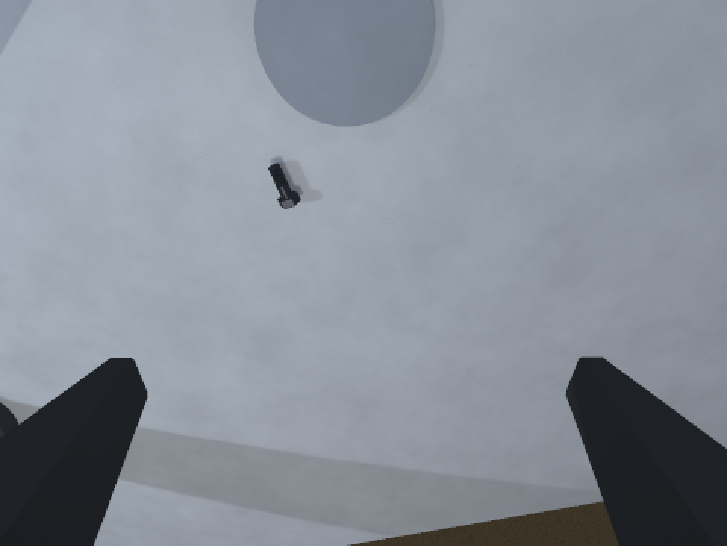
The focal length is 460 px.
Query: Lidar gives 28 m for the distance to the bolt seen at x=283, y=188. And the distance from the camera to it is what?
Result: It looks closer to 28.5 cm, so I'd double-check that 28 m.
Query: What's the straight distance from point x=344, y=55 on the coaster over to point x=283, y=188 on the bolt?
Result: 8.5 cm
